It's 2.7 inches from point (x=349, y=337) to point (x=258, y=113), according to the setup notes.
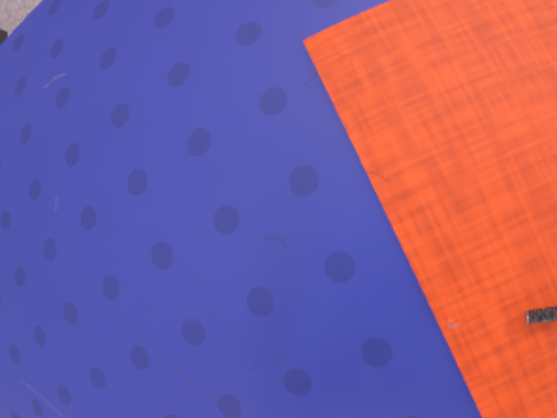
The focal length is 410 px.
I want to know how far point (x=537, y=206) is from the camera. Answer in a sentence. That's 3.6 inches.
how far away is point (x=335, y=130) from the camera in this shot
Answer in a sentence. The camera is 4.4 inches from point (x=335, y=130).
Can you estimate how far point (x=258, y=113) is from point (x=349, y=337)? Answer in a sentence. It's 2.7 inches, as stated.
